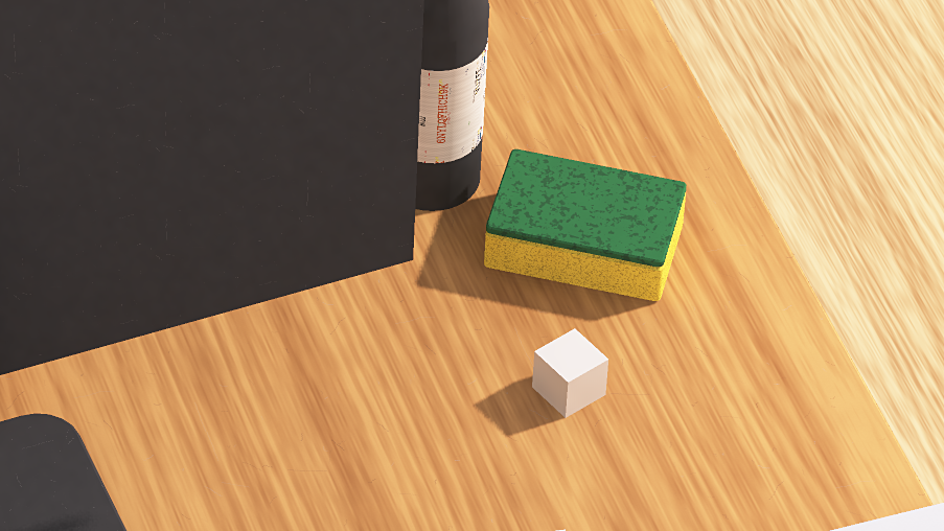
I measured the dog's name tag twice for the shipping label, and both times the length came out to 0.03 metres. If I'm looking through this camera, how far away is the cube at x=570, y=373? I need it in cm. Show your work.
Real span ≈ 4.4 cm
Edges: (537, 391), (602, 354)
Span in pixels = √((602 - 537)² + (391 - 354)²) = 75 px
Focal length ≈ 4940 px
Depth = focal length × real span / span in pixels = 4940 × 4.4 / 75 = 289.8 cm
